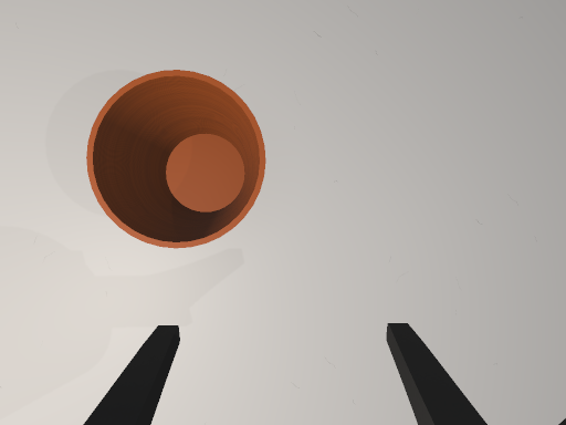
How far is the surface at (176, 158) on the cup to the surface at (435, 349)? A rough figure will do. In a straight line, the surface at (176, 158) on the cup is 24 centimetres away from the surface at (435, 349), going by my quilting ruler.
24 centimetres
